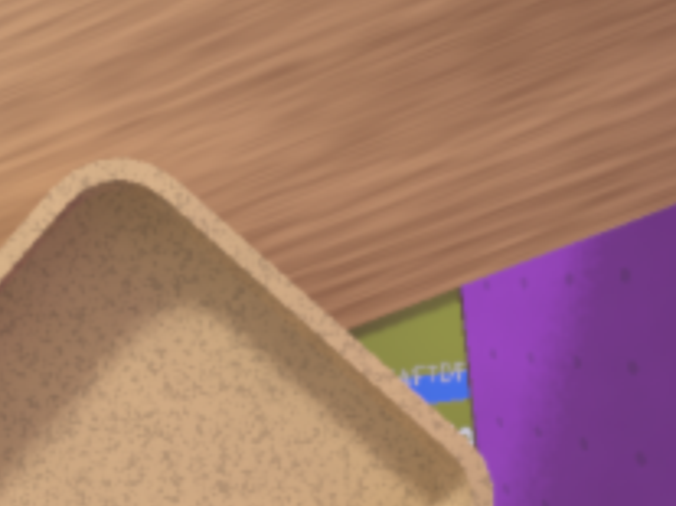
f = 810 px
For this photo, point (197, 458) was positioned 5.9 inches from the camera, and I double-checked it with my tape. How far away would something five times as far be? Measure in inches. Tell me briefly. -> It works out to 29.5 inches.
